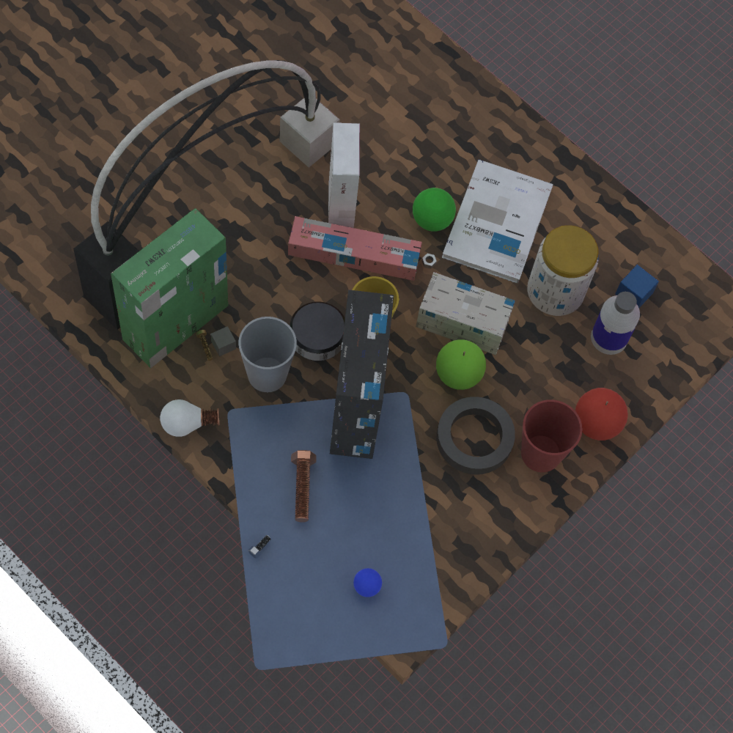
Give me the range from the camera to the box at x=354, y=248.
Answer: Roughly 2.45 m from the viewpoint.
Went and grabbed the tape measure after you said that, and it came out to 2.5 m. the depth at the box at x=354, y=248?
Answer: The camera is 2.5 m from the box at x=354, y=248.
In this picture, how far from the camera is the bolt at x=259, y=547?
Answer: 2.32 m from the camera.
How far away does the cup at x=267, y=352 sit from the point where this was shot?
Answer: 2.44 m from the camera.
